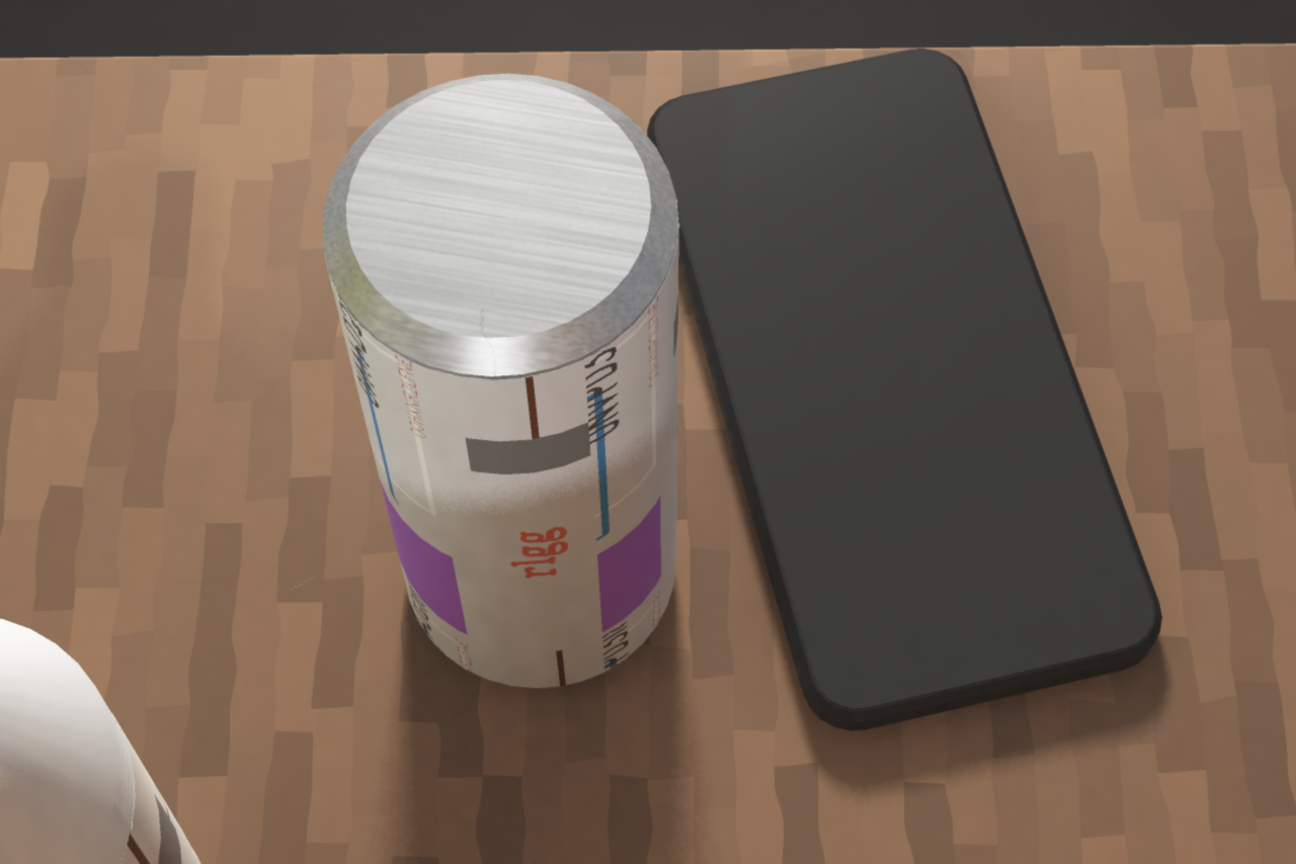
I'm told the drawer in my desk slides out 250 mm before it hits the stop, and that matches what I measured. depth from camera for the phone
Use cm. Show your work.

Real size ≈ 7.1 cm
Edge pixels: (728, 432), (1061, 337)
Size in pixels = √((1061 − 728)² + (432 − 337)²) = 346 px
Focal length ≈ 2380 px
Depth = focal length × real size / size in pixels = 2380 × 7.1 / 346 = 48.8 cm
